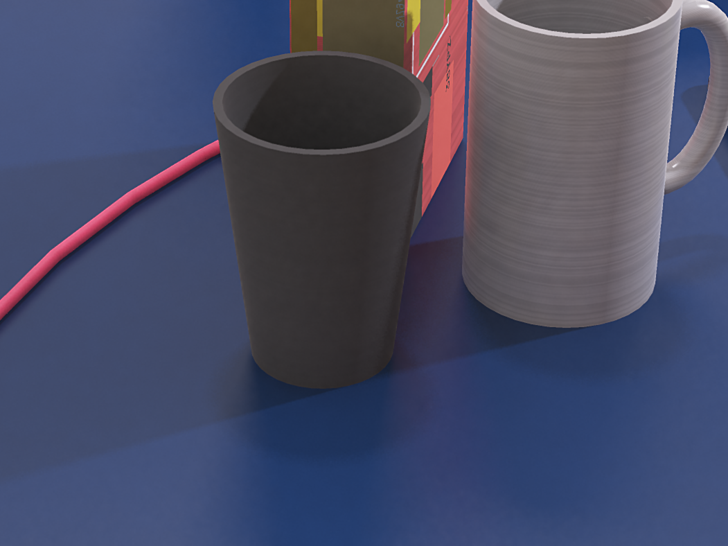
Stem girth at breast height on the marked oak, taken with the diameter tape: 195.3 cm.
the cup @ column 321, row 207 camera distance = 65.5 cm
